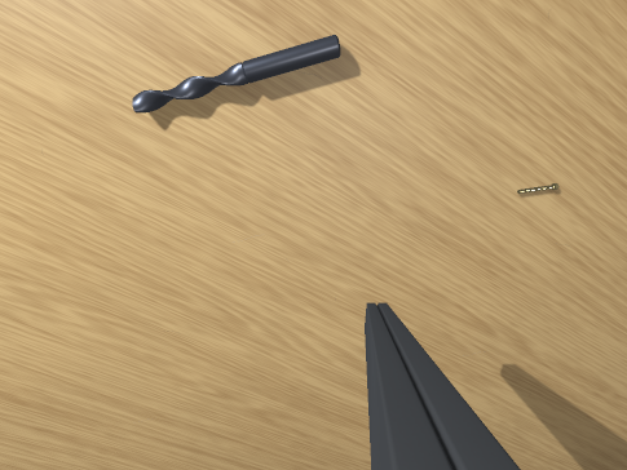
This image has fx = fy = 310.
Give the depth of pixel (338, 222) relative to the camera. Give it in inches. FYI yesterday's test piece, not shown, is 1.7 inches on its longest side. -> 9
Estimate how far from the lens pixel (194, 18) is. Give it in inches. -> 6.9
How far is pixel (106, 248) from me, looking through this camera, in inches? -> 9.1
